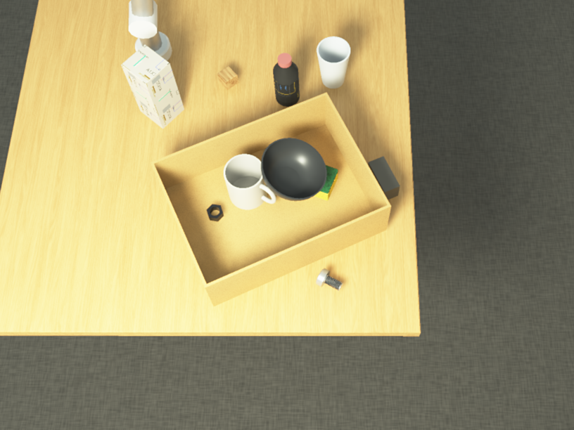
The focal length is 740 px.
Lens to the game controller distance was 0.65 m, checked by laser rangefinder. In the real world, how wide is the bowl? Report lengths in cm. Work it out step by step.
Depth ≈ 153.9 cm
Opposite edges: (261, 169), (326, 169)
Apparent span = 326 - 261 = 65 px
Actual span = depth · apparent span / focal length = 153.9 · 65 / 740 = 13.5 cm
